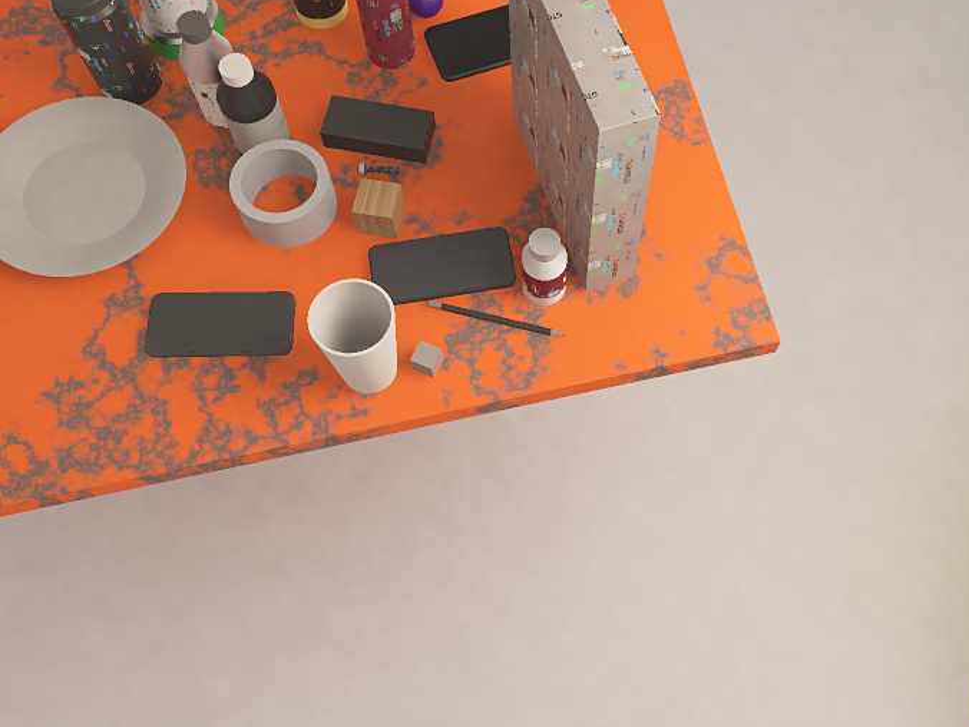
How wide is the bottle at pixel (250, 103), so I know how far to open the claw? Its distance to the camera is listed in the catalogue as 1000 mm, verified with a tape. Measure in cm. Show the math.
Depth = 100.0 cm (your figure)
Opposite edges: (222, 110), (274, 92)
Size in the image = sqrt((274 - 222)**2 + (110 - 92)**2) = 55 px
Focal length ~ 1080 px
True size = depth * size in the image / focal length = 100.0 * 55 / 1080 = 5.1 cm
